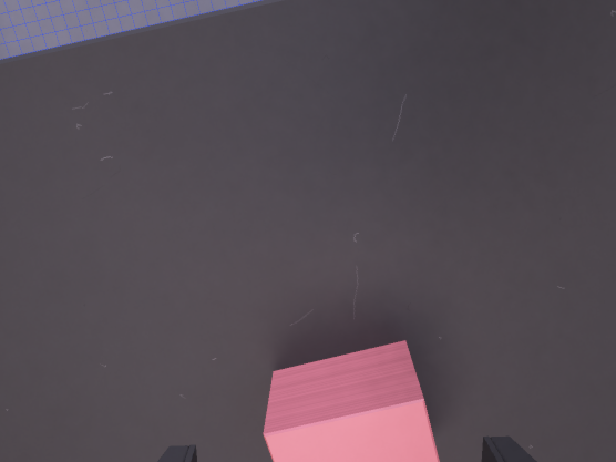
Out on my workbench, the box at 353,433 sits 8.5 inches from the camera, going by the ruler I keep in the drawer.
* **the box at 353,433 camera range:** 8.5 inches
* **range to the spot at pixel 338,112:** 9 inches
